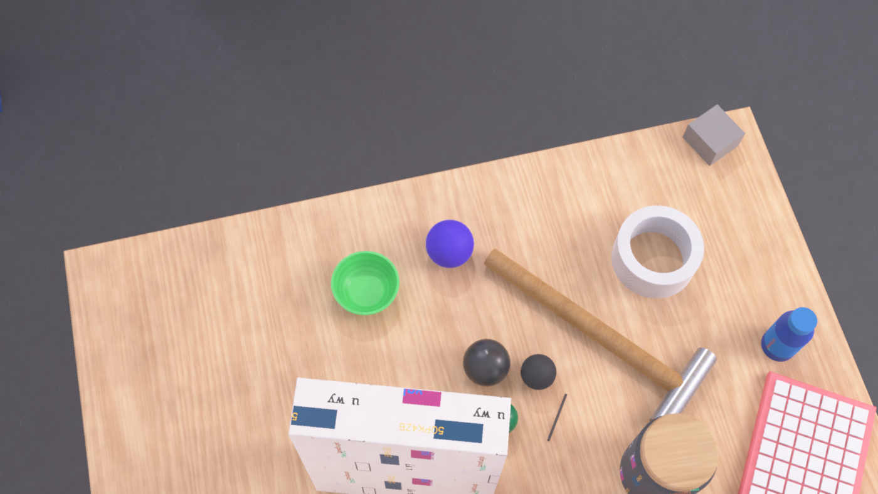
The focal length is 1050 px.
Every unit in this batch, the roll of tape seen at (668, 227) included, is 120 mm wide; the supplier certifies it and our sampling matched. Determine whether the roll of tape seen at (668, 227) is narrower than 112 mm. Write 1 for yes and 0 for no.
0

